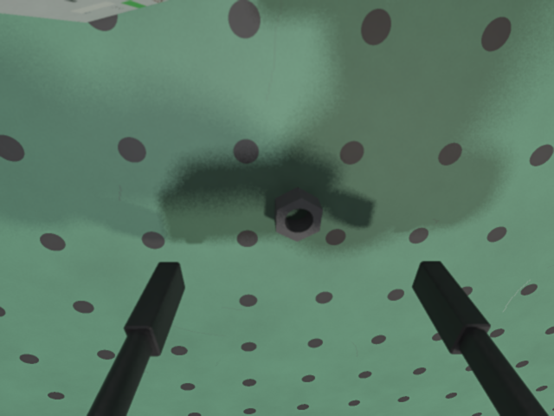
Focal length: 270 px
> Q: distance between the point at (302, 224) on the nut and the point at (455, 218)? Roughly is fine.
8 centimeters
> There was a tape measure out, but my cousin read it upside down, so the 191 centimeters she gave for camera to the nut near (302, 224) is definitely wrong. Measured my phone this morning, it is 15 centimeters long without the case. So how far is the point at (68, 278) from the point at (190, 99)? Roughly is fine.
11 centimeters
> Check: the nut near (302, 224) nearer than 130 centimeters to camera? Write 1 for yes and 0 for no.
1
